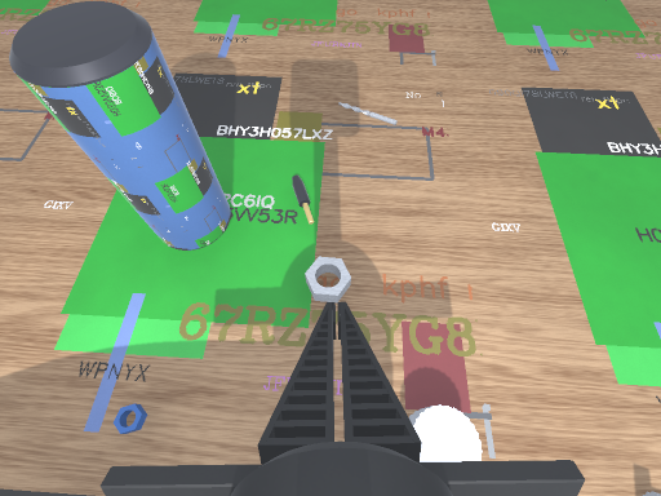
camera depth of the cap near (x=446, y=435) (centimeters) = 16.1
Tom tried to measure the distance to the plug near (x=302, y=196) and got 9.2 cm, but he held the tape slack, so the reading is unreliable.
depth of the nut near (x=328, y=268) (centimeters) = 22.2
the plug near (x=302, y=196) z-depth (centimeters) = 24.8
